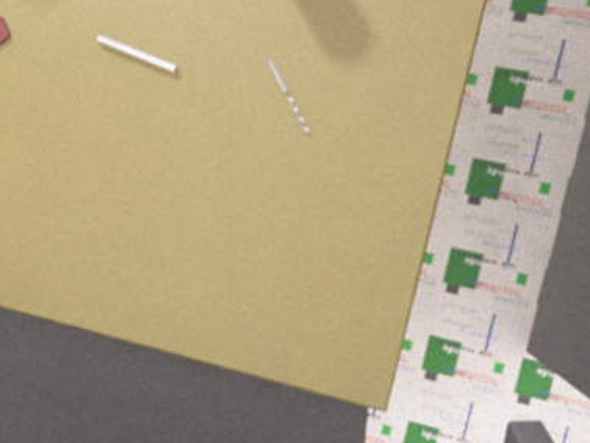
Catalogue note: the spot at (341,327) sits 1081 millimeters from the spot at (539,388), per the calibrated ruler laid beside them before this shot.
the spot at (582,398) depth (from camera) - 1534 millimeters
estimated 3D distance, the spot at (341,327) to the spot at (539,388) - 1081 millimeters
